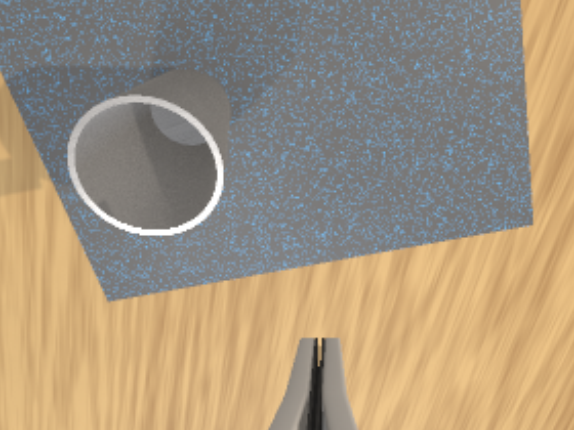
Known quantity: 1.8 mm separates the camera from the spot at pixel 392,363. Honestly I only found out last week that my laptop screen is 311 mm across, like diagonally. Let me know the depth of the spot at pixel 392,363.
About 419 mm, going by the photo. Is 1.8 mm a typo?
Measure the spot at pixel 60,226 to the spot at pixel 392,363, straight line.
About 242 mm.
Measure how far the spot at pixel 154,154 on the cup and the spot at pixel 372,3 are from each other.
About 142 mm.
